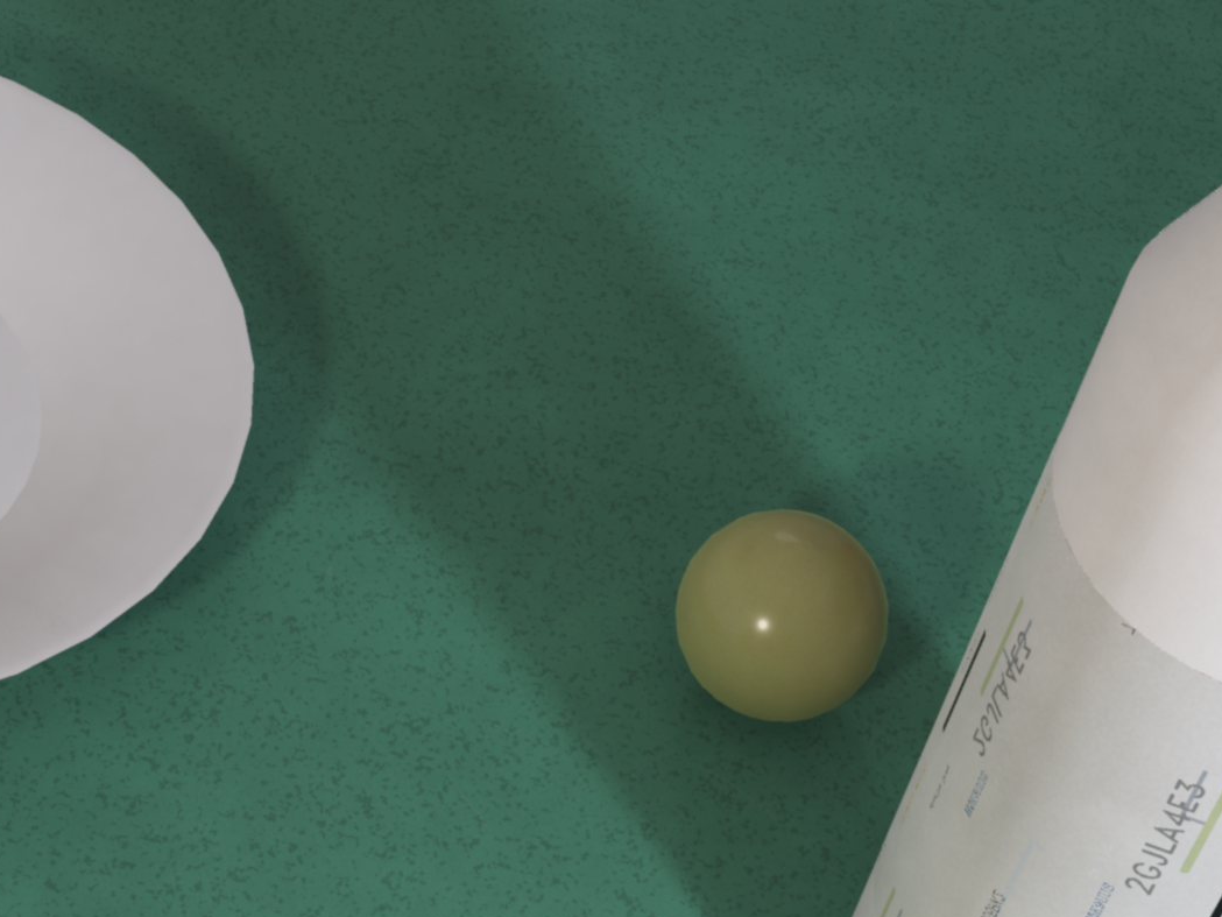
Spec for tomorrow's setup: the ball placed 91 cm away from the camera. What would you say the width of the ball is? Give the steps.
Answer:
Distance from the camera ≈ 65.9 cm
Opposite edges: (676, 609), (886, 620)
Size in pixels = √((886 − 676)² + (620 − 609)²) = 210 px
Focal length ≈ 3320 px
Real size = distance from the camera × size in pixels ÷ focal length = 65.9 × 210 ÷ 3320 = 4.2 cm
